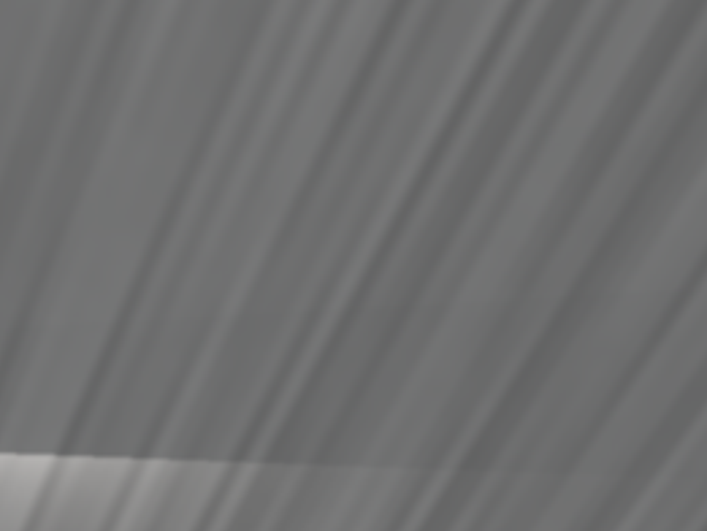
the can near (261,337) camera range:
2 centimetres
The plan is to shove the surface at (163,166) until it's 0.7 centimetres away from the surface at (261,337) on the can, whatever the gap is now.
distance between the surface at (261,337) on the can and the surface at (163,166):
0.5 centimetres
